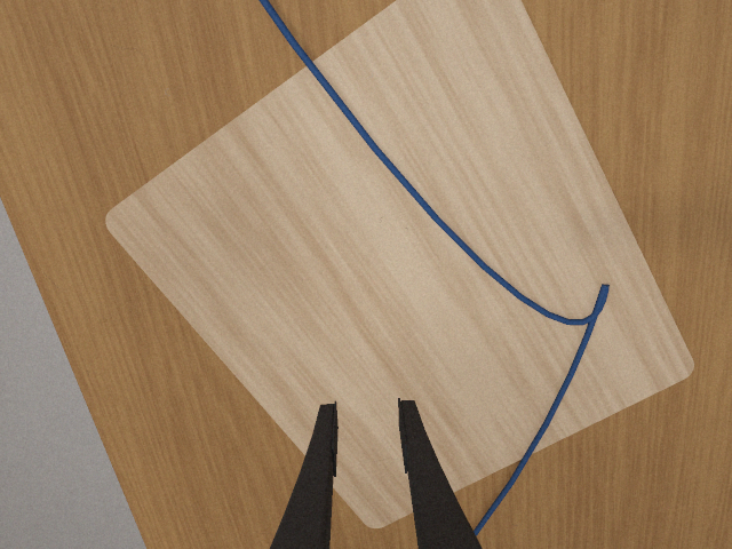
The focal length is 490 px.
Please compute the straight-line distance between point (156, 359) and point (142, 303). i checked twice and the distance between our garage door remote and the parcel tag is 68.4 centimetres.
4.1 centimetres.
